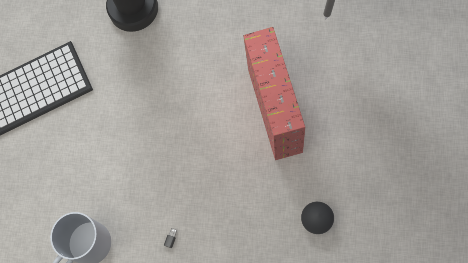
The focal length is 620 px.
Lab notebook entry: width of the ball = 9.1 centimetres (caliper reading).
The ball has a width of 9.1 centimetres.
